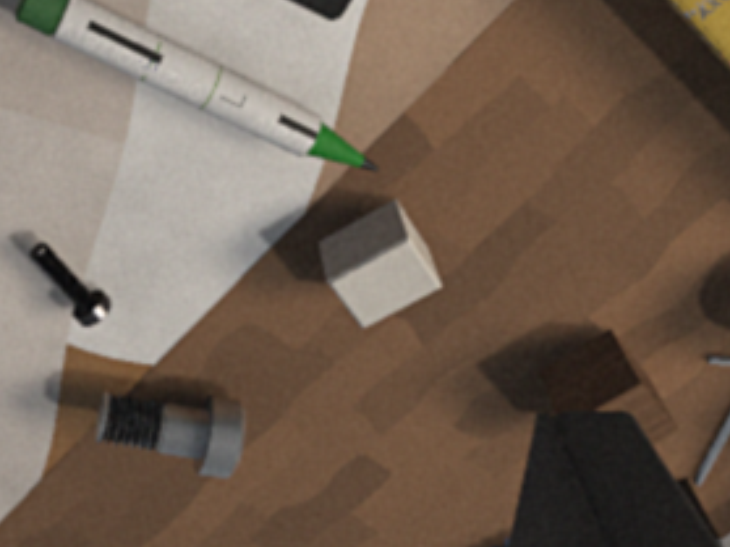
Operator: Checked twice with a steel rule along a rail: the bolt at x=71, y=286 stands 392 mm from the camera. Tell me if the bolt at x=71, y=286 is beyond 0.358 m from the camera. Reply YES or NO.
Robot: YES.
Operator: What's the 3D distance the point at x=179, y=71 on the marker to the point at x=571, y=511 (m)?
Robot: I get 0.239 m.
